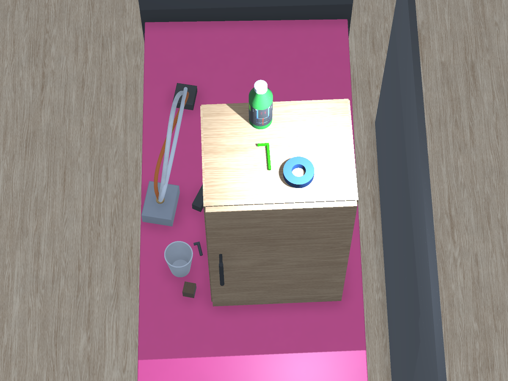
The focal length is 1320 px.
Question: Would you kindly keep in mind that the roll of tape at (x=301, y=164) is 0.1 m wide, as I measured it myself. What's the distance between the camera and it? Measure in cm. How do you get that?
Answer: Real size ≈ 10.0 cm (given)
Edges: (283, 172), (313, 172)
Apparent size = 313 - 283 = 30 px
Depth = focal length · real size / apparent size = 1320 · 10.0 / 30 = 440.0 cm
